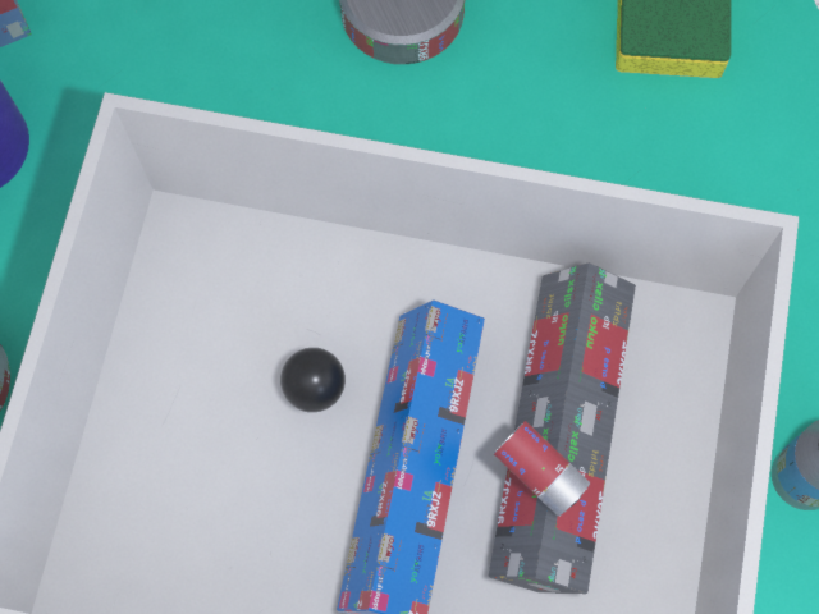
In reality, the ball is 1.5 inches wide.
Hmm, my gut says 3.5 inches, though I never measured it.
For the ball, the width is 1.5 inches.
